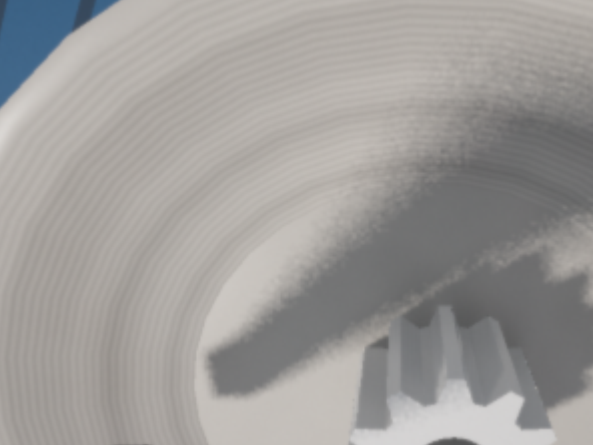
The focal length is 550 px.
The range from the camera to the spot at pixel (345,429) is 10.7 cm.
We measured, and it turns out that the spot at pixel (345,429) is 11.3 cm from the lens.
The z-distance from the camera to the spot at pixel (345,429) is 11.3 cm.
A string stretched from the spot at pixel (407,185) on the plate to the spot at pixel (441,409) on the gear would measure 3.8 cm.
